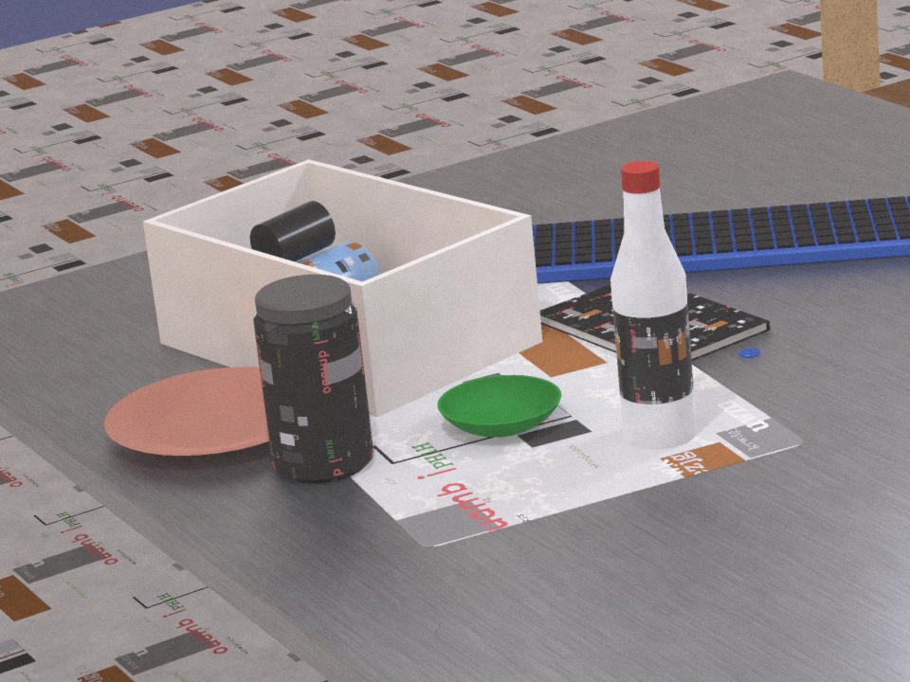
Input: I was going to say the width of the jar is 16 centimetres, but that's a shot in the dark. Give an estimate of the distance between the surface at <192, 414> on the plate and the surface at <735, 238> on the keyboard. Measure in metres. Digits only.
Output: 0.57
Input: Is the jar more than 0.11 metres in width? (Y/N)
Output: N.
